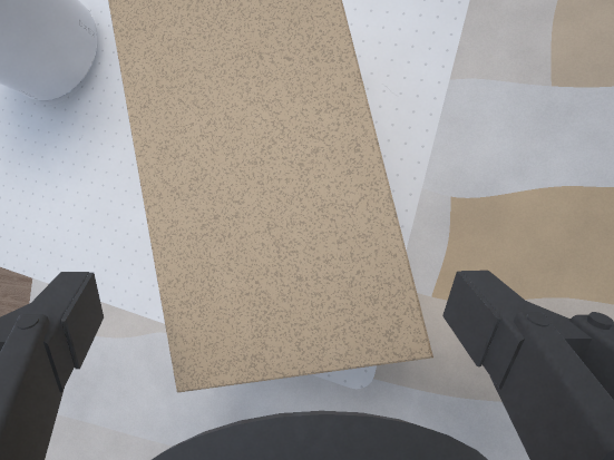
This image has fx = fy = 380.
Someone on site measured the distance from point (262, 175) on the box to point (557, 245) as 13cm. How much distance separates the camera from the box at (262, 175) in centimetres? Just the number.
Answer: 11.7
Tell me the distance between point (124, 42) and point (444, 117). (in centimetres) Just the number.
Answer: 13.6
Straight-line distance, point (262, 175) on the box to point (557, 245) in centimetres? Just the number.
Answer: 13
